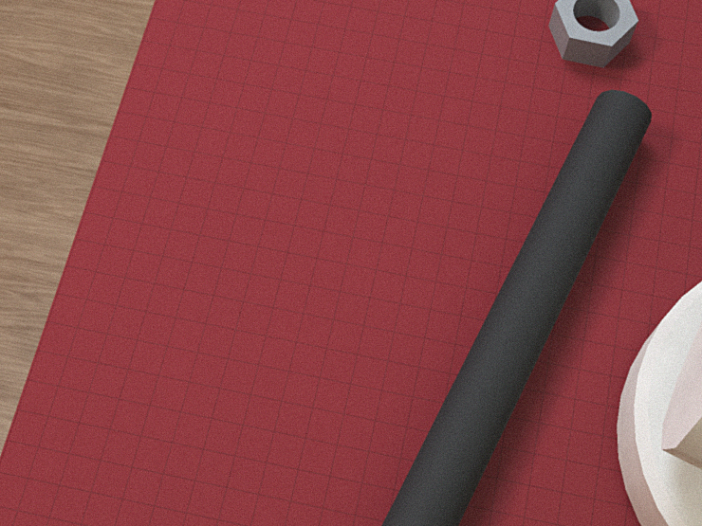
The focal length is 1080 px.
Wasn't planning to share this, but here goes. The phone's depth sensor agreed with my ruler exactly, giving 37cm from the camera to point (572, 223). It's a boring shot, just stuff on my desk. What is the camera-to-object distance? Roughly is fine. 37cm
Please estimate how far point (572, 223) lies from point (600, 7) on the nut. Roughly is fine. 10cm
